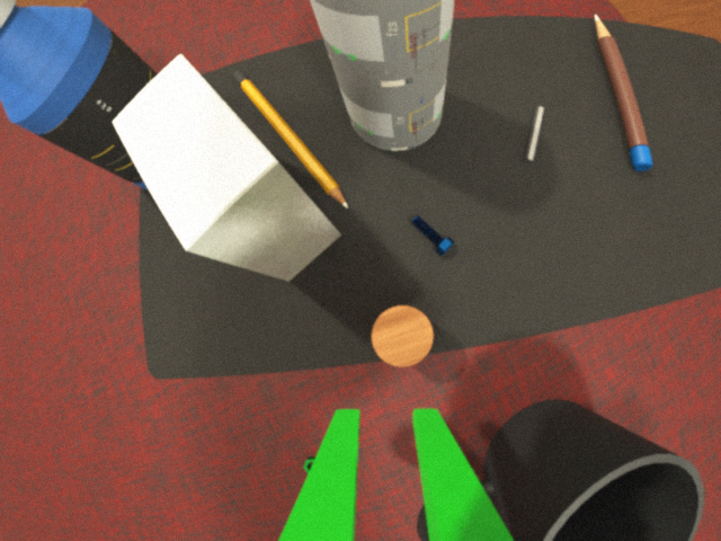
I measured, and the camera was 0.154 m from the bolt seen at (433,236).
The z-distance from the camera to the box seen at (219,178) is 0.085 m.
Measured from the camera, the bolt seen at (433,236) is 0.154 m away.
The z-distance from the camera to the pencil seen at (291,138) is 0.169 m.
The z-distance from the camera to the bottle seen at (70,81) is 0.093 m.
